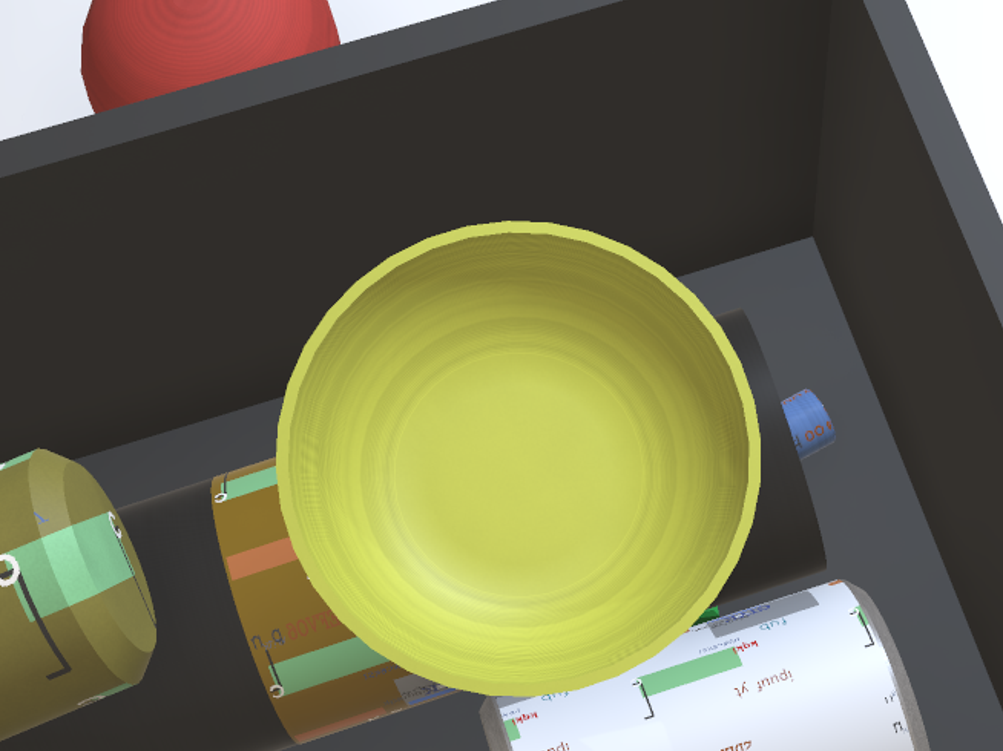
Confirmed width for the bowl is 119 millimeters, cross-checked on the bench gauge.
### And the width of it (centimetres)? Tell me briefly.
11.9 cm, as you mentioned.

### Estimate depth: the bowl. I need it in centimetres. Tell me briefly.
Depth: 67.6 cm.

